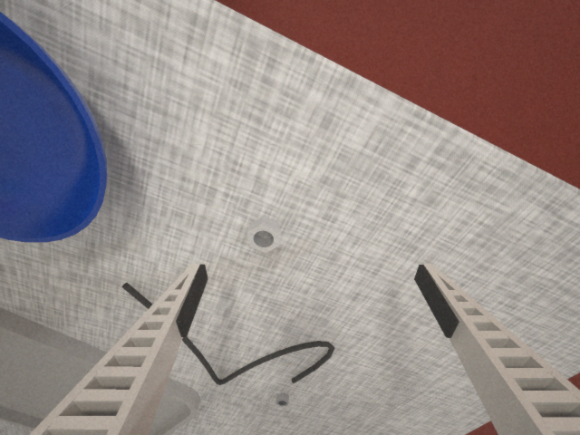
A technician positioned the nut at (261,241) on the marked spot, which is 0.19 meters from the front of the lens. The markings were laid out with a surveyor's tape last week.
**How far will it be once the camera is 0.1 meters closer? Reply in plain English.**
That would be 0.09 meters.

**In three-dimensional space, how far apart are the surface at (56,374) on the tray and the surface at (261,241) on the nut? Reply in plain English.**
It comes to 0.3 meters.

